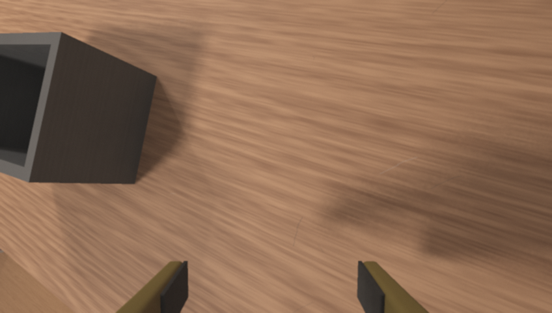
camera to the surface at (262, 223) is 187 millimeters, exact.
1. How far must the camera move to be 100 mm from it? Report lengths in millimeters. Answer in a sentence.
It works out to 87 mm.
